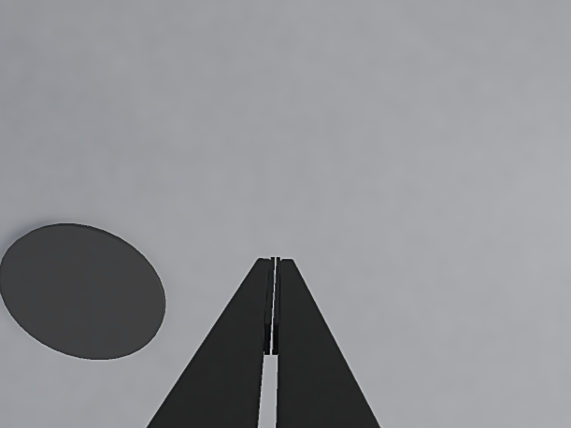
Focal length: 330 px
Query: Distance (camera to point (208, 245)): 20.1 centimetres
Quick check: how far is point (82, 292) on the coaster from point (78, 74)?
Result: I get 13 centimetres.
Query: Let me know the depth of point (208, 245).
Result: The depth is 20.1 centimetres.
